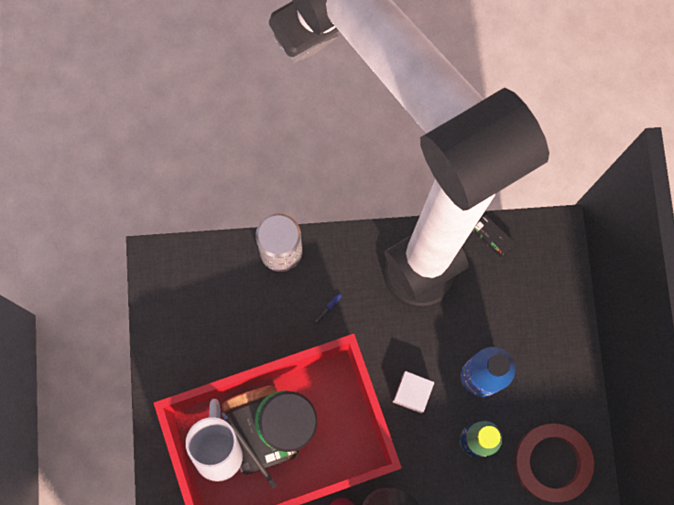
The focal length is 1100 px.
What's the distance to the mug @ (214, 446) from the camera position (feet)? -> Roughly 5.2 feet
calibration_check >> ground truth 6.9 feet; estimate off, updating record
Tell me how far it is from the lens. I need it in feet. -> 6.9 feet
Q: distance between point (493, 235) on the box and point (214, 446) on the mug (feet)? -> Roughly 2.3 feet
